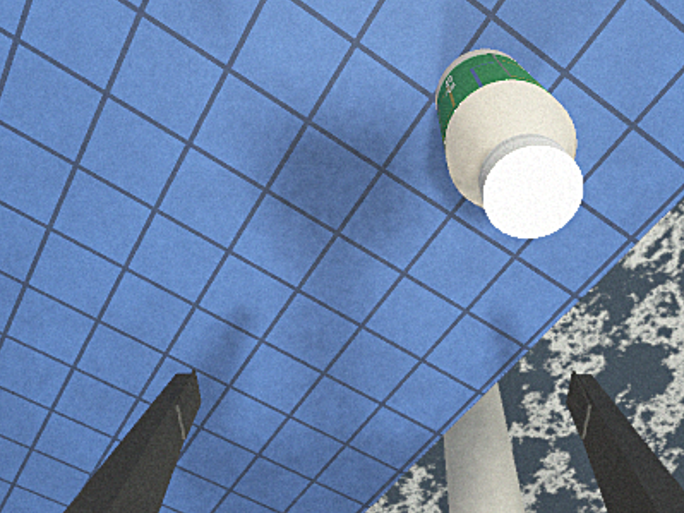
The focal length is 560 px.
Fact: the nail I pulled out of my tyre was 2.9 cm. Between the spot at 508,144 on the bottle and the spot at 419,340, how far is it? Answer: approx. 20.8 cm
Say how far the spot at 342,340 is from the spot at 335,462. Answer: approx. 11.1 cm
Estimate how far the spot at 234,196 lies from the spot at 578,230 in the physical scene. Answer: approx. 19.6 cm
